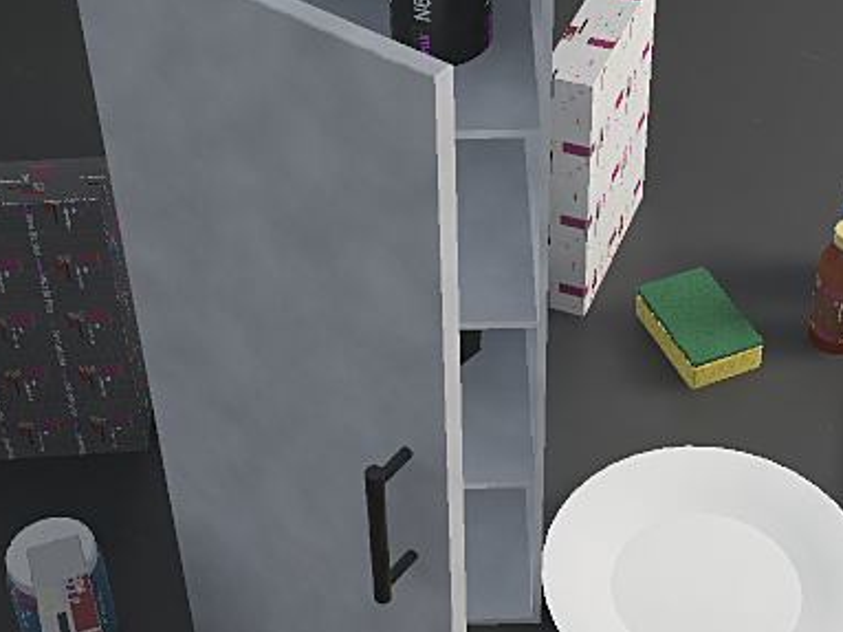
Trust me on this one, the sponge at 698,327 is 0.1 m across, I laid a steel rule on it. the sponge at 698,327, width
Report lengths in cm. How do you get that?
Physical size ≈ 10.0 cm, as given
There's nothing to calculate: the width is 10.0 cm.
